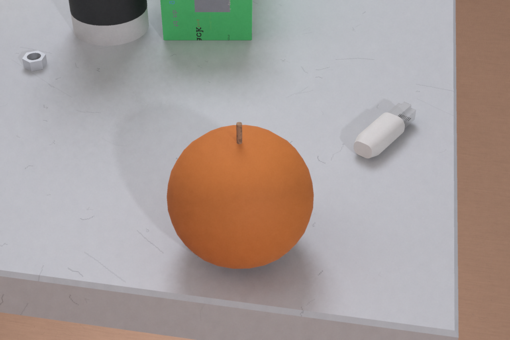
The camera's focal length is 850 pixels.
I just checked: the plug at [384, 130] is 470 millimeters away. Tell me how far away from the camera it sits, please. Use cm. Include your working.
Depth ~ 47.0 cm, as given
Answer: 47.0 cm
